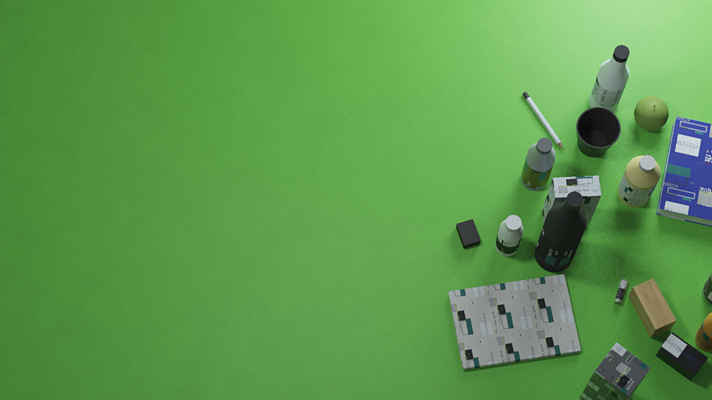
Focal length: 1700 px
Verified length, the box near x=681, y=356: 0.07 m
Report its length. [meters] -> 0.07 m
